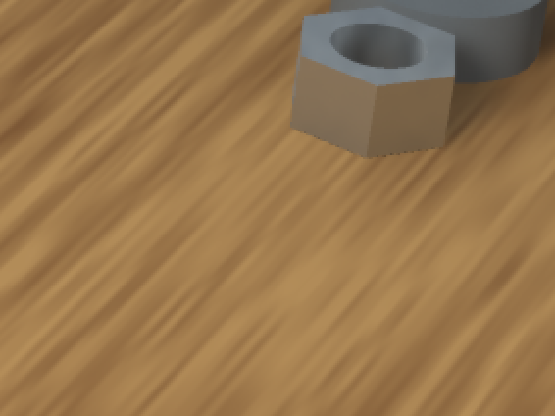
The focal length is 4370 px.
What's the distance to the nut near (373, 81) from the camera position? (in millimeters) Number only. 1069
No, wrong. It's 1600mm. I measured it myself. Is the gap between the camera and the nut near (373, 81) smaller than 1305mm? No.
